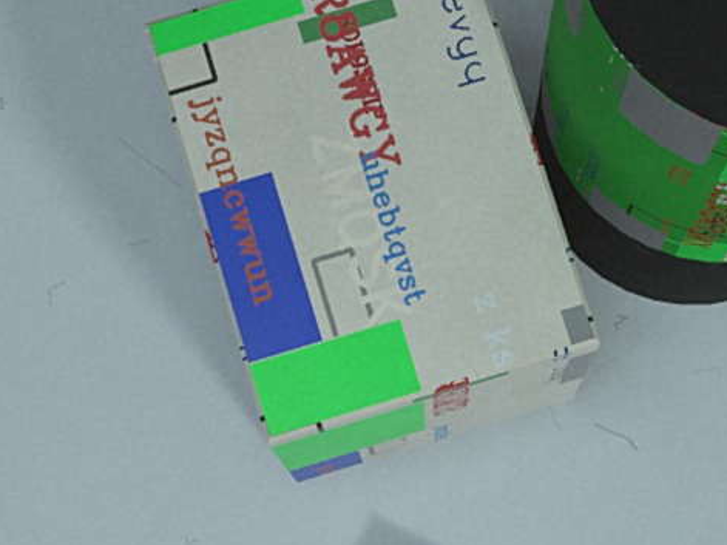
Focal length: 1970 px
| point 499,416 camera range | 352 millimetres. |
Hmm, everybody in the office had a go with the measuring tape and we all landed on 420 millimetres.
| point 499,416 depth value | 420 millimetres. |
